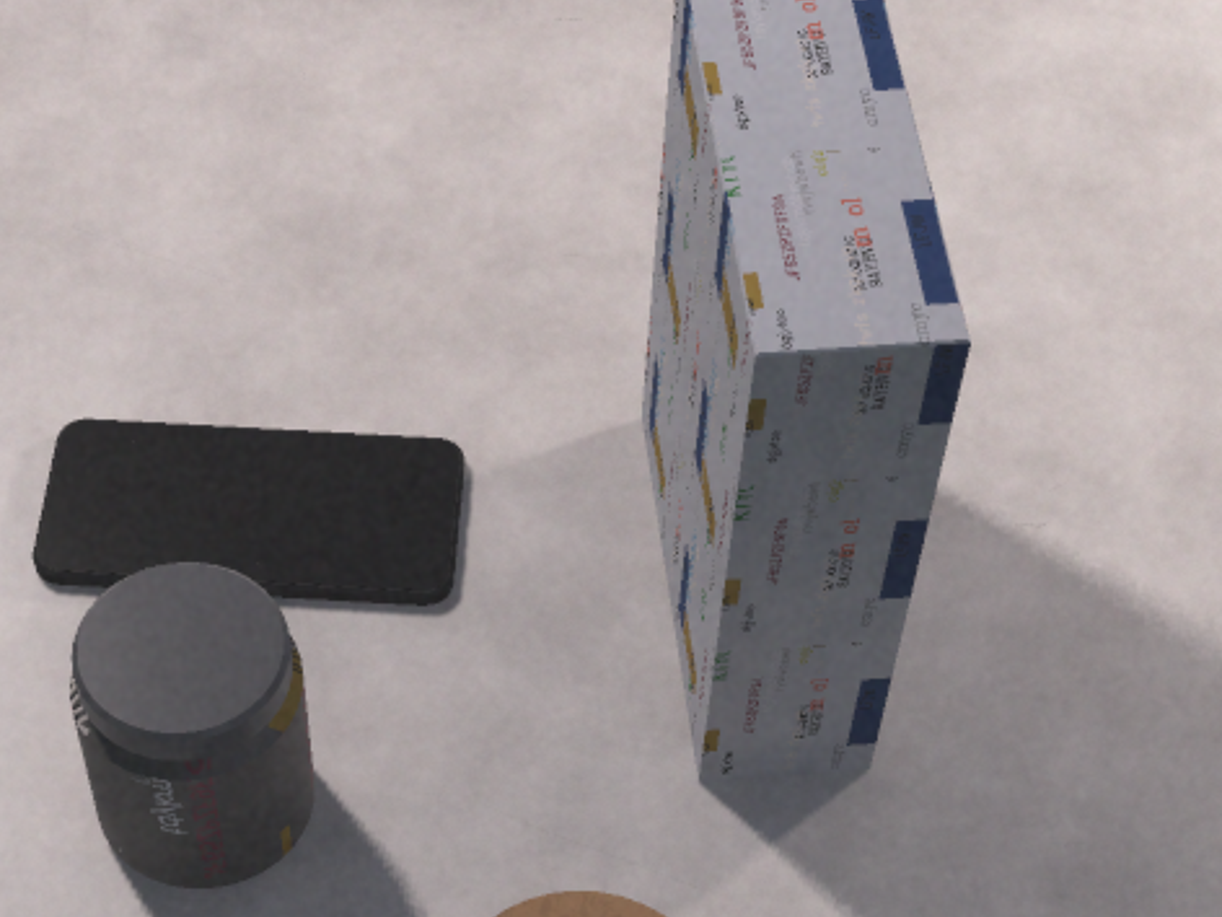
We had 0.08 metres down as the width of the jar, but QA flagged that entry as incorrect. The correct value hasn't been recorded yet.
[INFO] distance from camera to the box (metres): 0.71
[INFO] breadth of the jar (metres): 0.07
